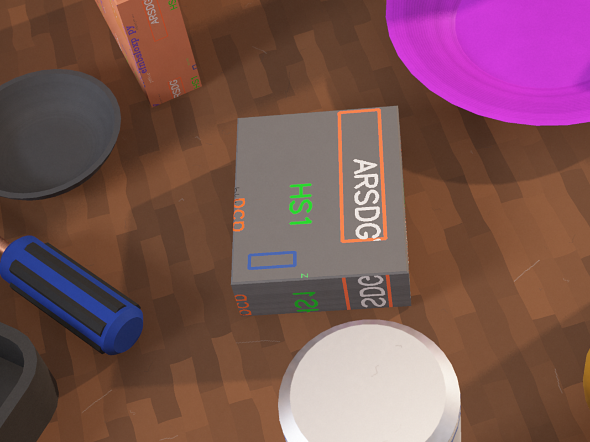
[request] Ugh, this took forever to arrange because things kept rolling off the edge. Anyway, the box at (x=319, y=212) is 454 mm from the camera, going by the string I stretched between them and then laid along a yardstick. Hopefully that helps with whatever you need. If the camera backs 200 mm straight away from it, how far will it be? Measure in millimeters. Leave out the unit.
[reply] 654
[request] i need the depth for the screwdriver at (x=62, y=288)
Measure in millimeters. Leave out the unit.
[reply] 453
